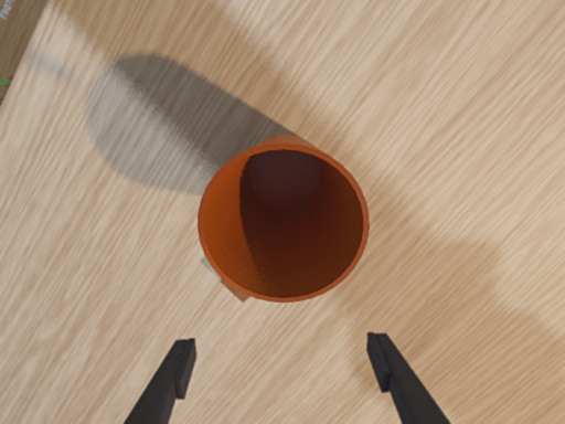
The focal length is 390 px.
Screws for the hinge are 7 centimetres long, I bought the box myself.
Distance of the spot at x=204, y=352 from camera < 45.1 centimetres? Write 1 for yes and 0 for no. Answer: 1
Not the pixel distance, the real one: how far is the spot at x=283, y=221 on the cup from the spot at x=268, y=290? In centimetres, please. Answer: 8.4 centimetres
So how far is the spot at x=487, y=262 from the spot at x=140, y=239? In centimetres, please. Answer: Approximately 29.5 centimetres.
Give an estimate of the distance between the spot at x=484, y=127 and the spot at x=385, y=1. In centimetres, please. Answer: Looks like 11.8 centimetres.
